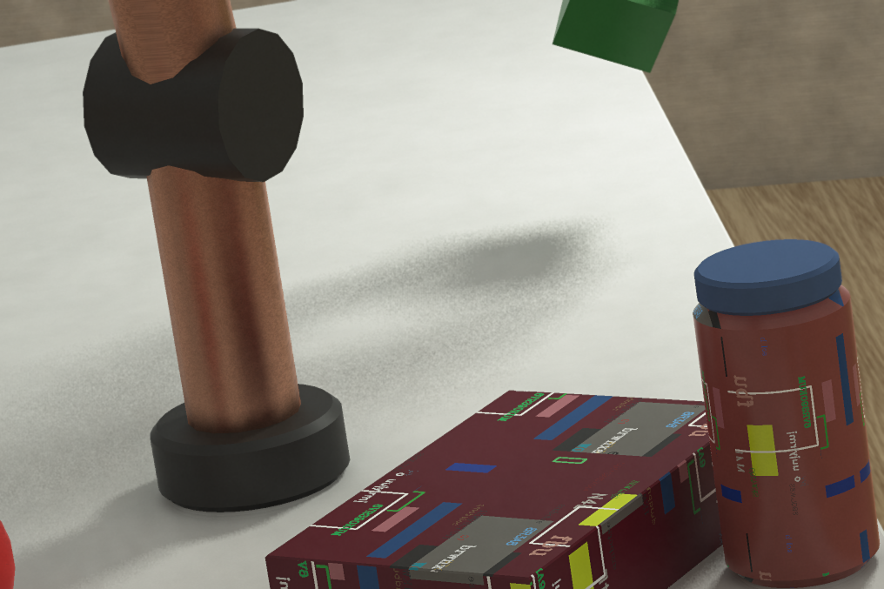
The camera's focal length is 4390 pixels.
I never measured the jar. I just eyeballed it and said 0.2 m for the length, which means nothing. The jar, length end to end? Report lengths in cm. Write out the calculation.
Depth ~ 192.7 cm
Edge pixels: (763, 241), (806, 586)
Apparent size = sqrt((806 - 763)**2 + (586 - 241)**2) = 348 px
Real size = depth * apparent size / focal length = 192.7 * 348 / 4390 = 15.3 cm
